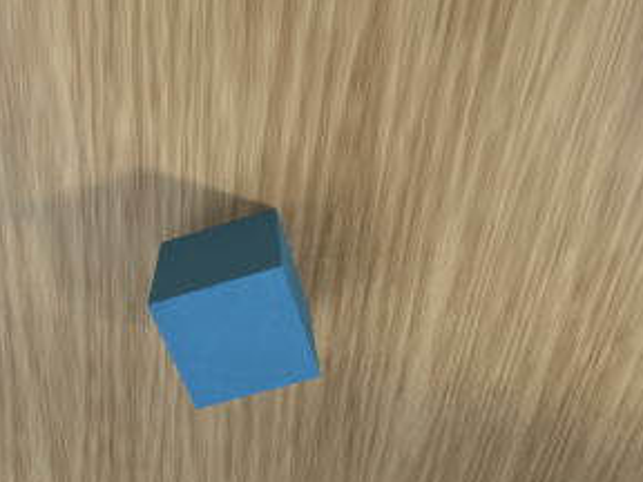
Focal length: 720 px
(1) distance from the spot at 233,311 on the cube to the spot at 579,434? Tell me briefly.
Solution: 126 mm
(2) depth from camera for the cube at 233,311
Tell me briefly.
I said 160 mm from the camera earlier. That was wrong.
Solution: 159 mm.
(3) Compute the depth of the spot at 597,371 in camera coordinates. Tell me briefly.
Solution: 217 mm.
